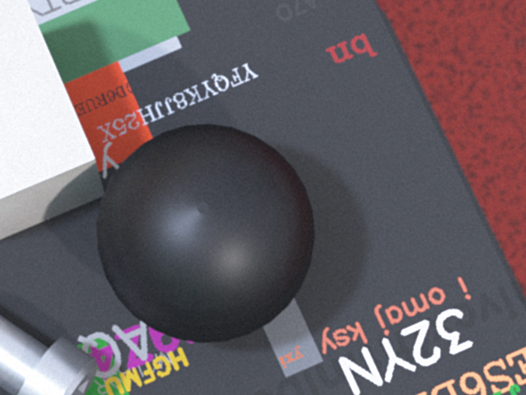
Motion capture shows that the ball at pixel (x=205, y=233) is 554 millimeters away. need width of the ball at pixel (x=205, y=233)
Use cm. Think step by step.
Depth = 55.4 cm (from the question)
Endpoints: (102, 264), (310, 202)
Apparent size = √((310 - 102)² + (264 - 202)²) = 217 px
Focal length ≈ 2180 px
Actual size = depth · apparent size / focal length = 55.4 · 217 / 2180 = 5.5 cm
